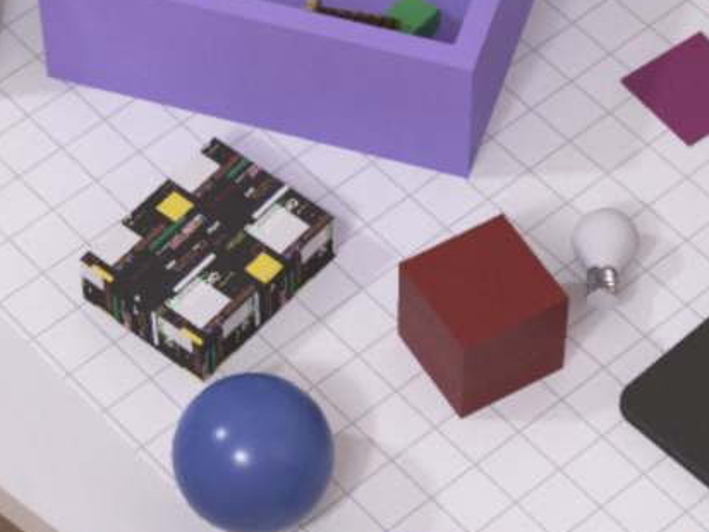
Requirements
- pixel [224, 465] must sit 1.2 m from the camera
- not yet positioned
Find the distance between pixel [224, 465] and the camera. approx. 1.26 m
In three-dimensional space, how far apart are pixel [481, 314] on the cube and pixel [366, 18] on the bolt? approx. 0.19 m
